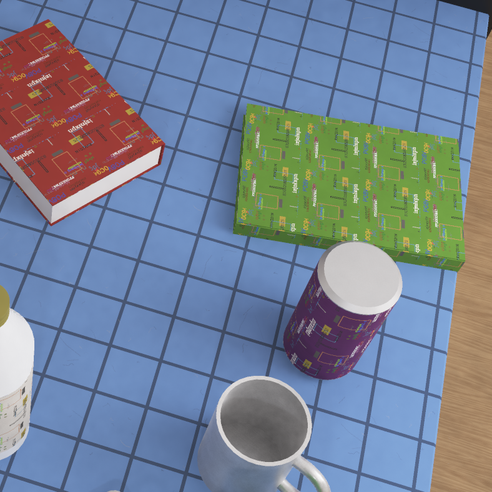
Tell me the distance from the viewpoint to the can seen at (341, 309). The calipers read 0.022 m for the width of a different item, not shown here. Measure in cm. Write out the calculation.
Actual size ≈ 6.4 cm
Endpoints: (303, 291), (378, 329)
Apparent size = √((378 − 303)² + (329 − 291)²) = 84 px
Focal length ≈ 1030 px
Depth = focal length × actual size / apparent size = 1030 × 6.4 / 84 = 78.5 cm
